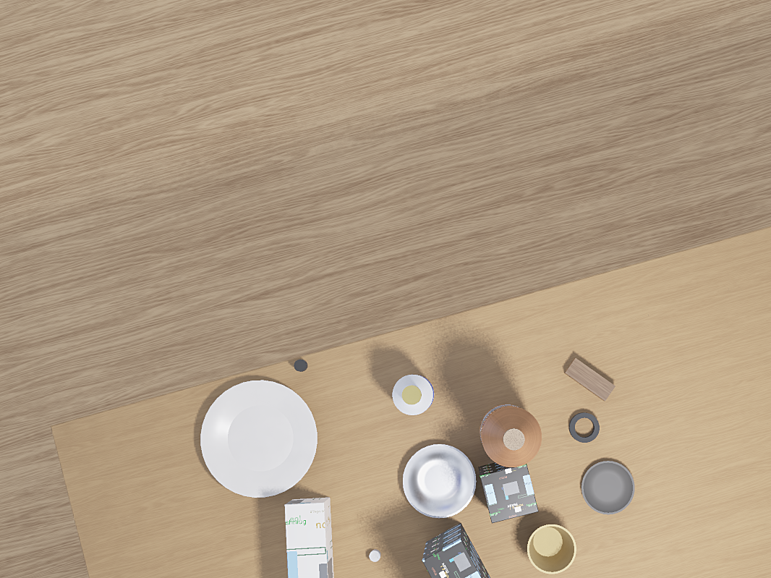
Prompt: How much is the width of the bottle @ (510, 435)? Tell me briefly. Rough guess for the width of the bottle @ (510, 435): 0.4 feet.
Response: 0.3 feet, roughly.

